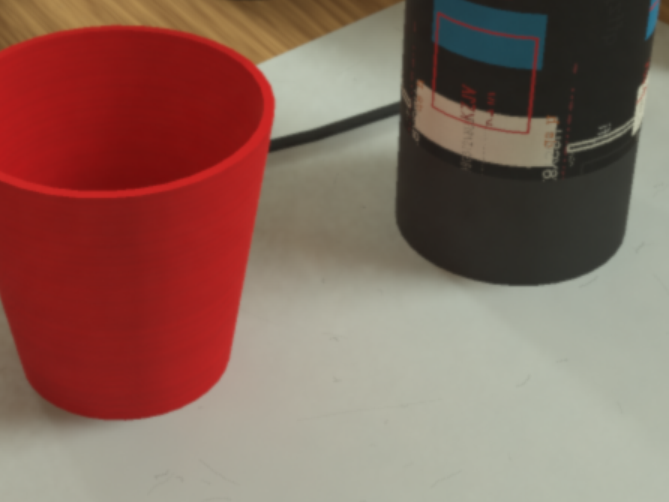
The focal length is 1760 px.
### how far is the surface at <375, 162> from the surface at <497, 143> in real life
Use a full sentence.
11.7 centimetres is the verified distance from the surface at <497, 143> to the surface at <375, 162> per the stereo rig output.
The vector from the surface at <497, 143> to the surface at <375, 162> has a length of 11.7 centimetres.

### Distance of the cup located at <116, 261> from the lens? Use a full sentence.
Along the camera's viewing axis, the cup located at <116, 261> is 57.9 centimetres out.

